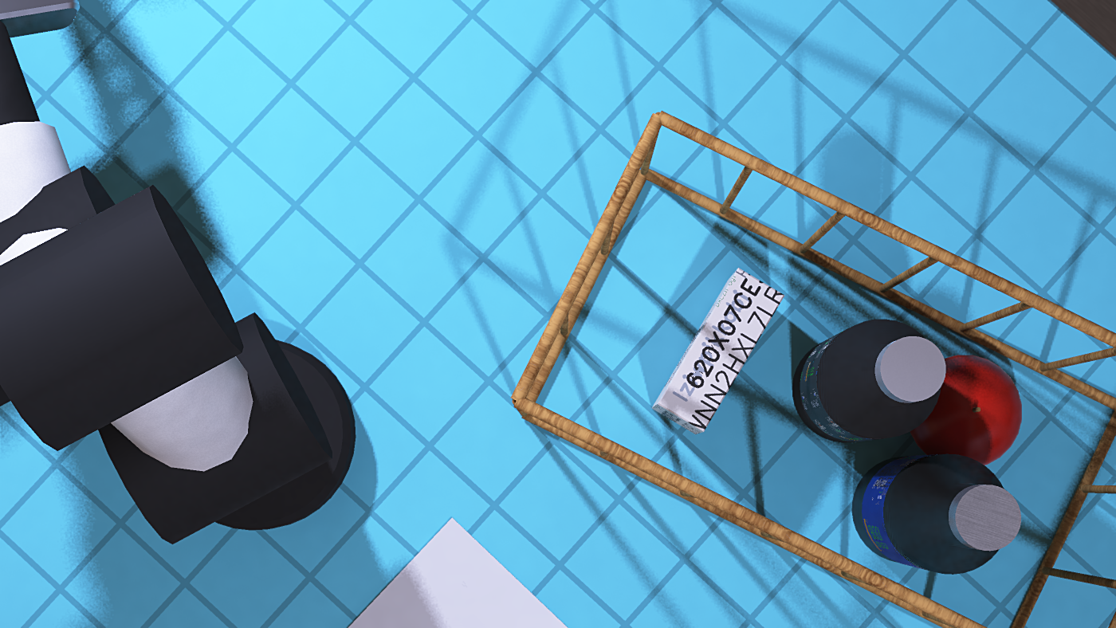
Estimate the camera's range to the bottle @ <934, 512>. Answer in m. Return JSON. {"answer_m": 0.99}
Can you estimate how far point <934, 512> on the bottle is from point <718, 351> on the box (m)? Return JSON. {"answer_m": 0.168}
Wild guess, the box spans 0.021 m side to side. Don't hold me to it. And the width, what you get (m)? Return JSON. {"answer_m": 0.03}
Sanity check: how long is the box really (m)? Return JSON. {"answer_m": 0.089}
